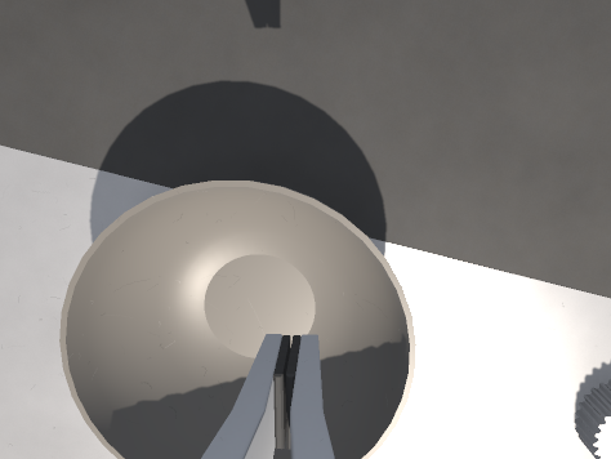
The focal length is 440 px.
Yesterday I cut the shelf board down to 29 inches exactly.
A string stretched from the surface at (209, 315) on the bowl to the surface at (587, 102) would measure 10 inches.
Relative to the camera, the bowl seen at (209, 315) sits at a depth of 11 inches.
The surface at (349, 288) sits 10 inches from the camera.
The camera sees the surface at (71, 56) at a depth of 10 inches.
